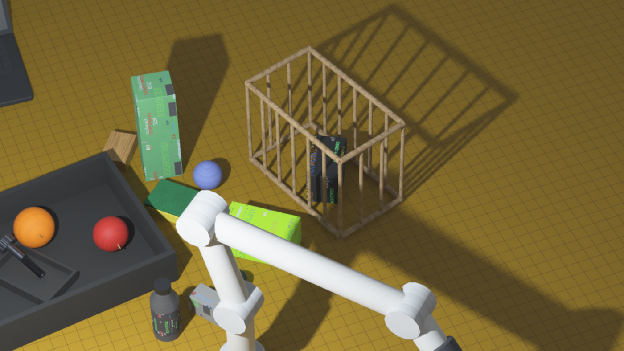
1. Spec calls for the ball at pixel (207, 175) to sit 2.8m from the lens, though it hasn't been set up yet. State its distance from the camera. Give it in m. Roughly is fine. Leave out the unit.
3.4
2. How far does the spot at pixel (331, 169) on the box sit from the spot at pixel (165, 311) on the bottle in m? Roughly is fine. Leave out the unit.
0.5
